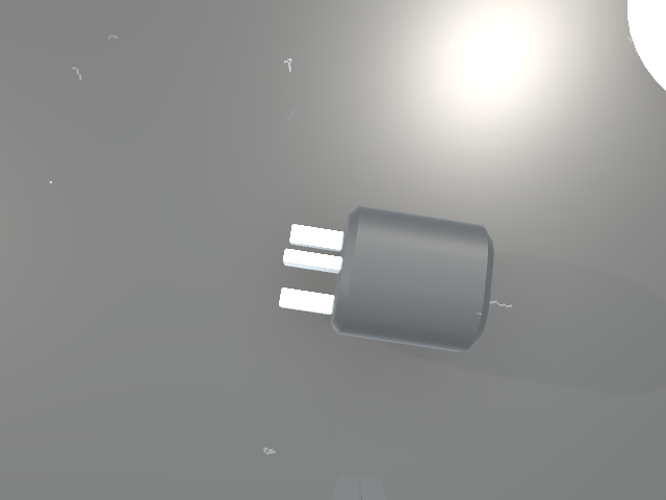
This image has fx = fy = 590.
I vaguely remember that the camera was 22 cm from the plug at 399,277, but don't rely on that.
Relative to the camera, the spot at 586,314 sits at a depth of 21.4 cm.
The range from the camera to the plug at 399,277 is 17.3 cm.
